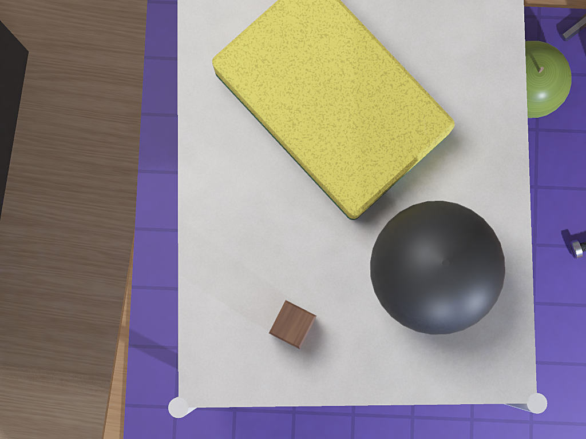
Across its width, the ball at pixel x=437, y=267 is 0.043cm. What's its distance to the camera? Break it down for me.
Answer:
0.043cm can't be right, so I'll go by the picture.
Actual span ≈ 6.5 cm
Edge pixels: (383, 228), (492, 307)
Span in pixels = √((492 - 383)² + (307 - 228)²) = 135 px
Focal length ≈ 1180 px
Depth = focal length · actual span / span in pixels = 1180 · 6.5 / 135 = 56.8 cm
